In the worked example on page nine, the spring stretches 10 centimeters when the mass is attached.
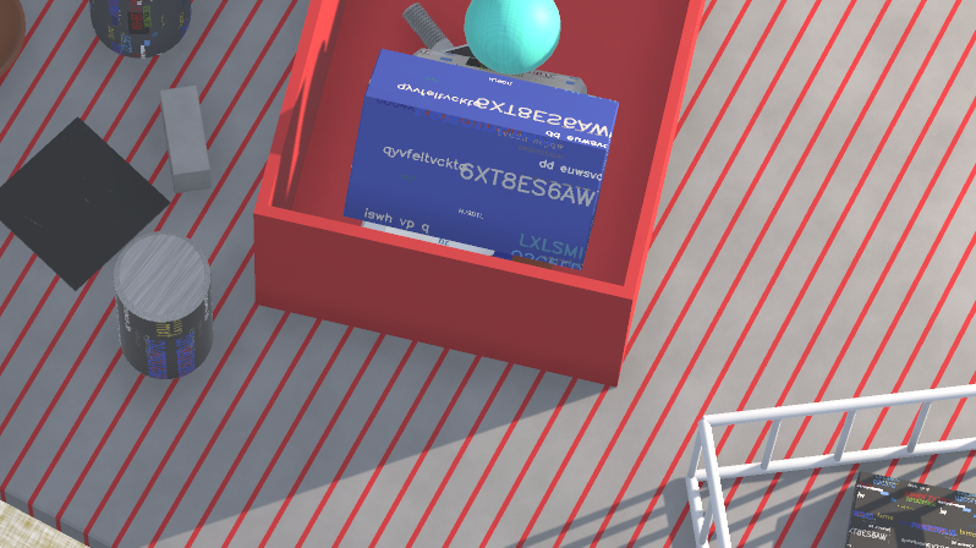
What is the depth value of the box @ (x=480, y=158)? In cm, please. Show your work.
True size ≈ 11.7 cm
Opposite edges: (460, 243), (498, 74)
Size in the image = √((498 − 460)² + (243 − 74)²) = 173 px
Focal length ≈ 4670 px
Distance = focal length × true size ÷ size in the image = 4670 × 11.7 ÷ 173 = 315.8 cm
